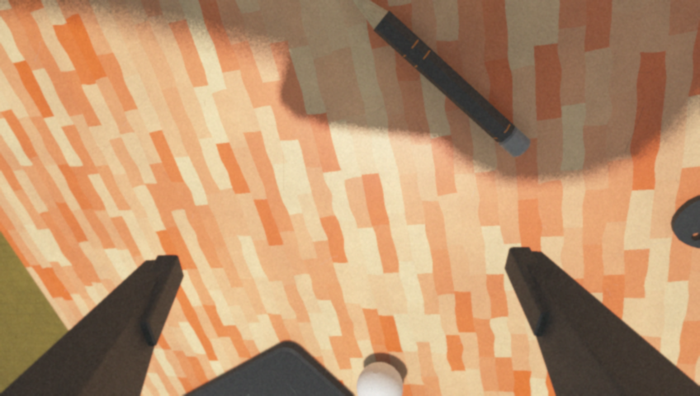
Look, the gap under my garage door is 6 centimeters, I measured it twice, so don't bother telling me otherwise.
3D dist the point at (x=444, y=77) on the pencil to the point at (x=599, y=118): 7 centimeters
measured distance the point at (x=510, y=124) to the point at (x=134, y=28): 18 centimeters
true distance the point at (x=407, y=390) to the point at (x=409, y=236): 12 centimeters
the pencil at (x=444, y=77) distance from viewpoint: 19 centimeters
